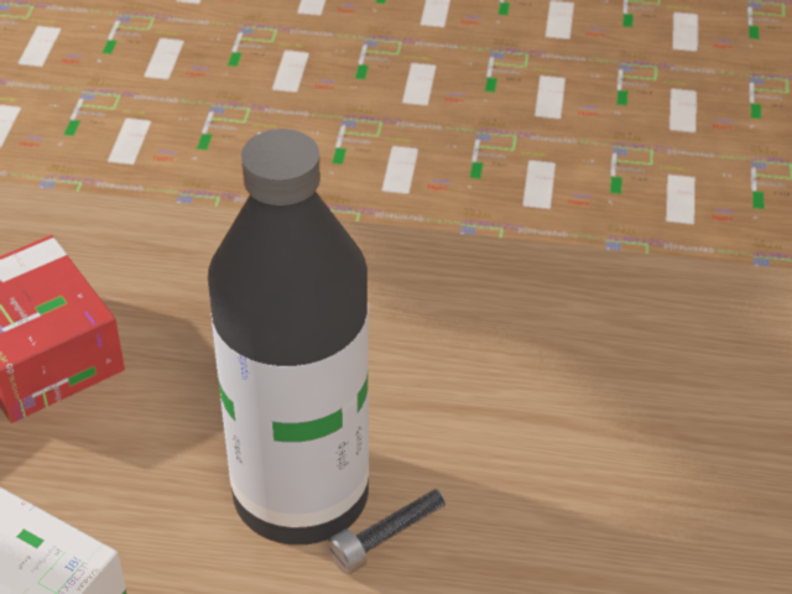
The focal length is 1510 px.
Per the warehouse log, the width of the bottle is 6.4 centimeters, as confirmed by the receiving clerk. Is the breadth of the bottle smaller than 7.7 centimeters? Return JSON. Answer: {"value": true}
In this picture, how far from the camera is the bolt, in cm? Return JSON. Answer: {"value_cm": 69.4}
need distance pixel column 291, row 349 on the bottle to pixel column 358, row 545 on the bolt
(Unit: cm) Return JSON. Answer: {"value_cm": 12.4}
